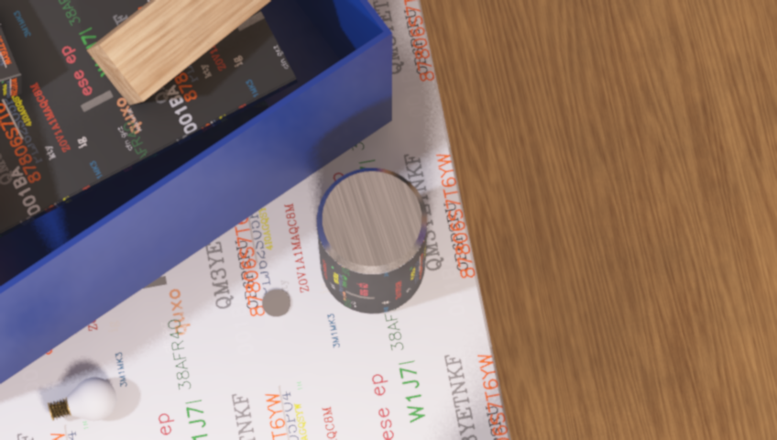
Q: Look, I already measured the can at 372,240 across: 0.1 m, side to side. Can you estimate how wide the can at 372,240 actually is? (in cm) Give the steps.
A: Actual size ≈ 10.0 cm (given)
Answer: 10.0 cm
